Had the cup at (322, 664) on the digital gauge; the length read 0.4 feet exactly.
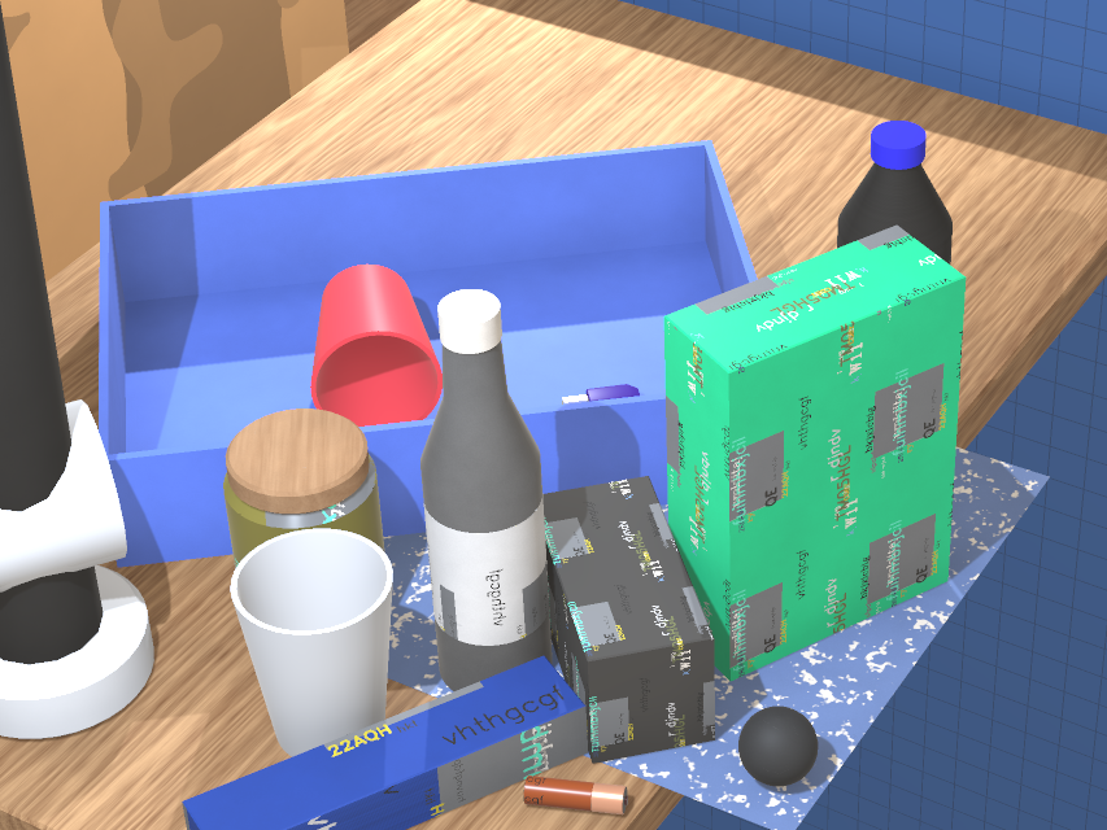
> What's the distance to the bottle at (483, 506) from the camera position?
That's 5.2 feet.
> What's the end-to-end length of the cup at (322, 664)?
It's 0.4 feet, as stated.
